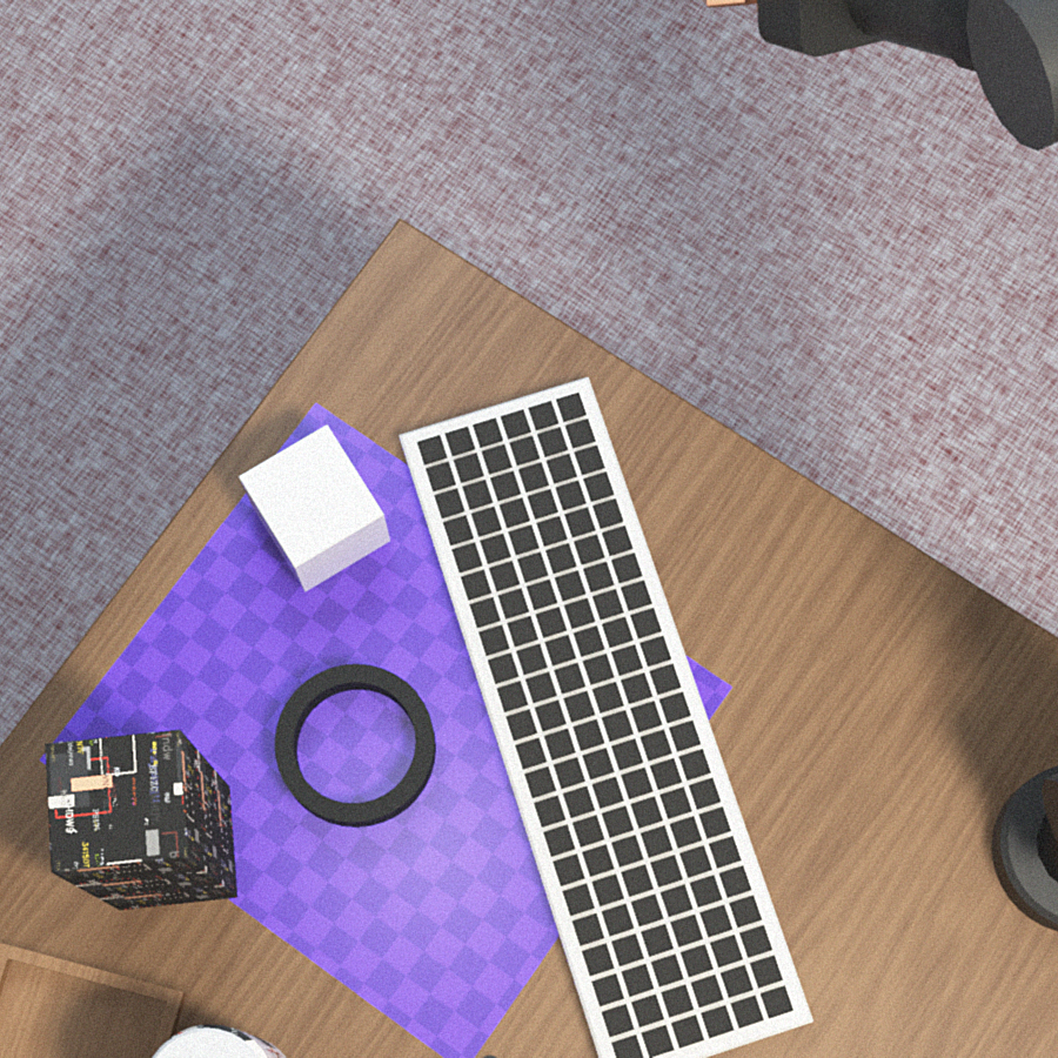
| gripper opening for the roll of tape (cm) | 9.9 |
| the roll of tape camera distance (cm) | 137 |
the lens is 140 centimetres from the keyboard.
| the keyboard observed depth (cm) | 140 |
